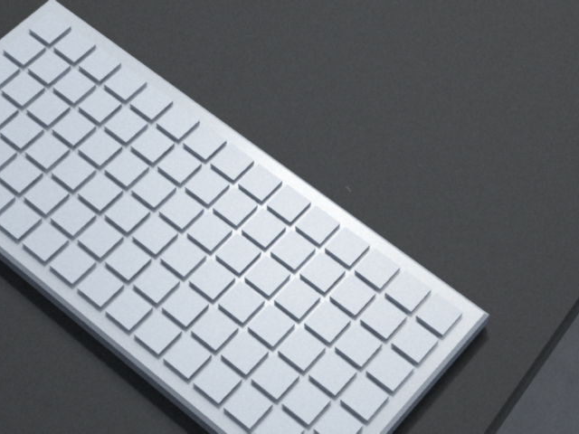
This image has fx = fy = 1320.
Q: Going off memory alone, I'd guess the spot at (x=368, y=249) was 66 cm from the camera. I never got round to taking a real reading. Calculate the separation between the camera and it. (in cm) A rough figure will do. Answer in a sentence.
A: The z-distance from the camera to the spot at (x=368, y=249) is 65 cm.
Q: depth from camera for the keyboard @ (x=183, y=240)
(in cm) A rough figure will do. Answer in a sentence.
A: In camera coordinates, the keyboard @ (x=183, y=240) has a depth of 65 cm.
